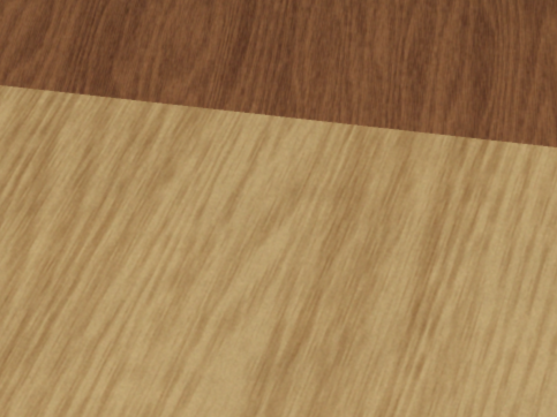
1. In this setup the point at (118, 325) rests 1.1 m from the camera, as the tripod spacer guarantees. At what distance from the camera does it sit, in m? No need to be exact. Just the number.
1.1
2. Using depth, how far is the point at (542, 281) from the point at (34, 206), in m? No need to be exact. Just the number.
0.2
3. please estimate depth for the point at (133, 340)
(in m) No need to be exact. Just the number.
1.1
